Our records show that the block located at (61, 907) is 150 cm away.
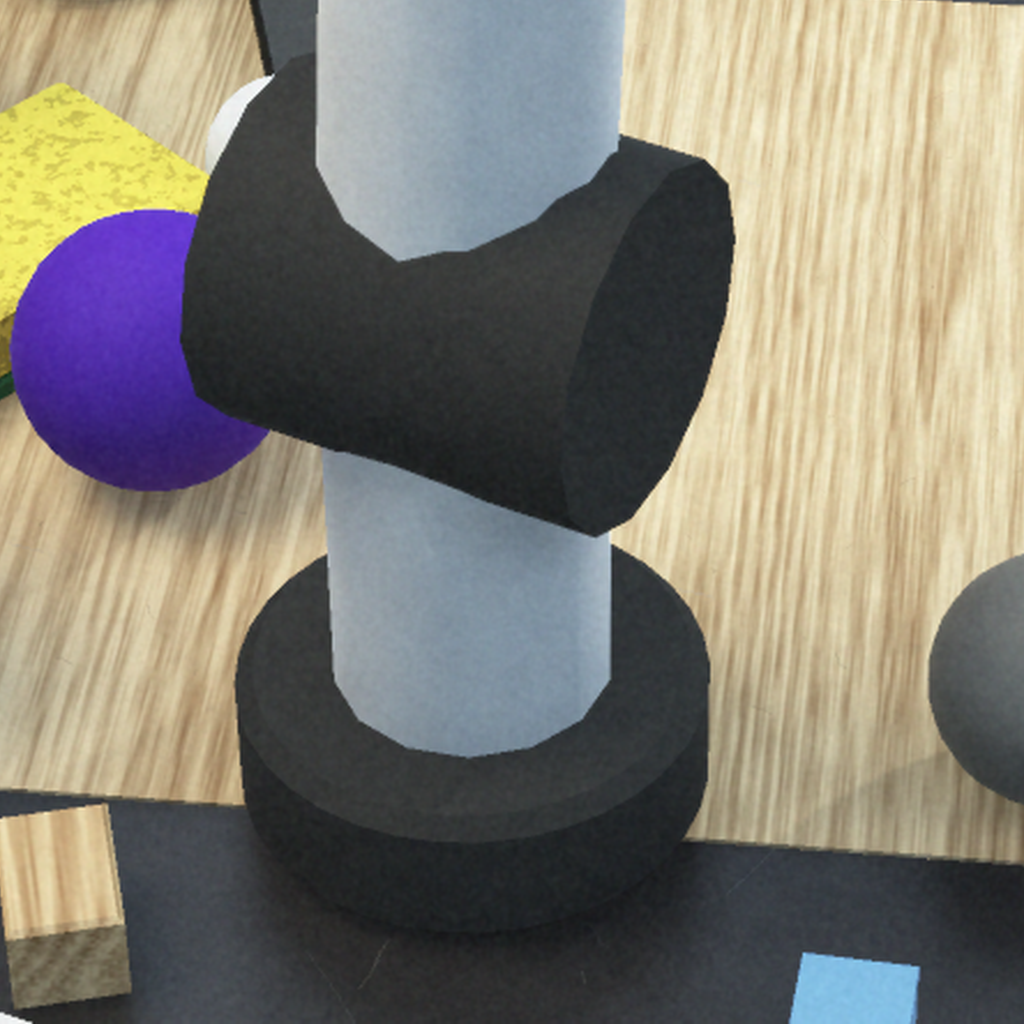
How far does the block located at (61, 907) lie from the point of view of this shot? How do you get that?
Distance = 150.0 cm (as stated)
Answer: 150.0 cm
